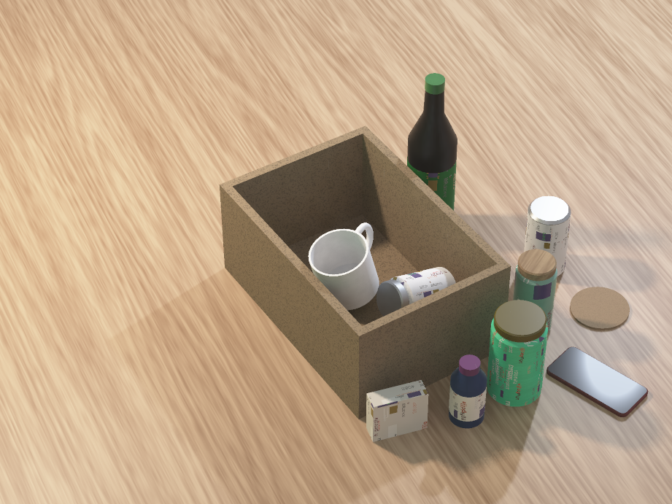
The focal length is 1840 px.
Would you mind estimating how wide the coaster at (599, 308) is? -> 0.09m.
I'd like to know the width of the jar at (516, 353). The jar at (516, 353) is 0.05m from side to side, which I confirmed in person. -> 0.05m.
